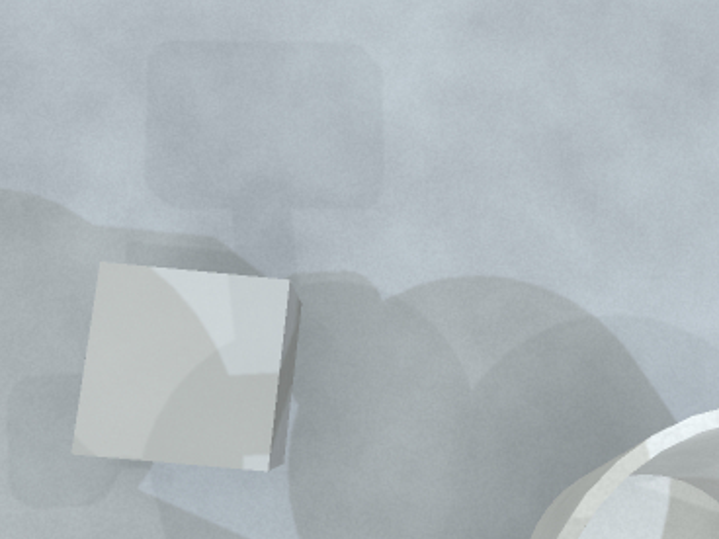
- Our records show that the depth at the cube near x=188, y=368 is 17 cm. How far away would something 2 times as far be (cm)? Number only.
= 34
